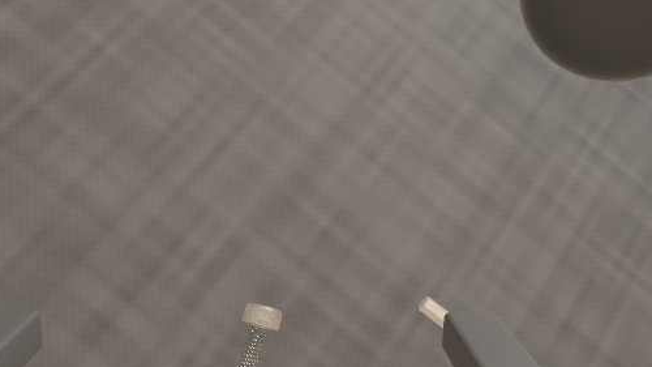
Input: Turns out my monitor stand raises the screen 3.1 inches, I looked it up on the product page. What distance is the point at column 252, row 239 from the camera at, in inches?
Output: Roughly 5.8 inches from the viewpoint.
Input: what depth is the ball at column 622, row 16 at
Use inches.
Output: Maybe 5.7 inches.
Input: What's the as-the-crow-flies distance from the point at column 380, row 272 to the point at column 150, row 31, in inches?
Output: 3.6 inches or so.
